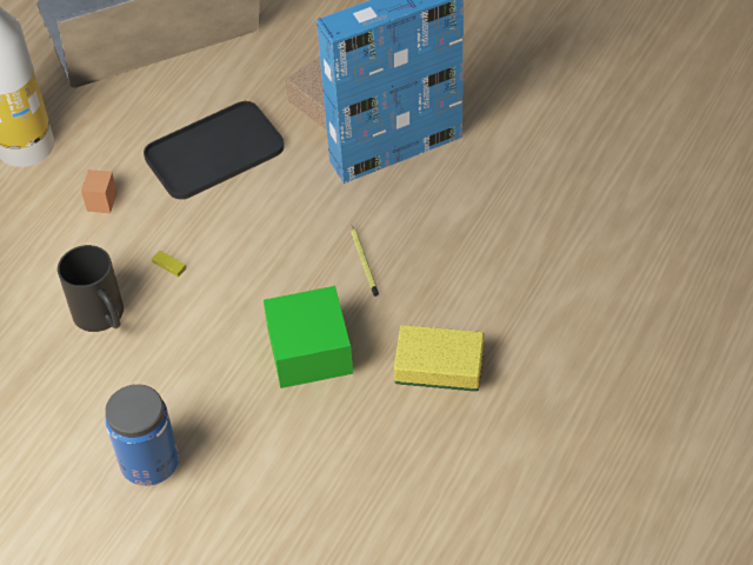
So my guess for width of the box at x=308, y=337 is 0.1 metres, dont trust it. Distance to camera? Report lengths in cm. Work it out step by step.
Actual span ≈ 10.1 cm
Opposite edges: (270, 344), (345, 329)
Apparent span = sqrt((345 - 270)^2 + (344 - 329)^2) = 76 px
Focal length ≈ 1560 px
Distance = focal length * actual span / apparent span = 1560 * 10.1 / 76 = 207.3 cm
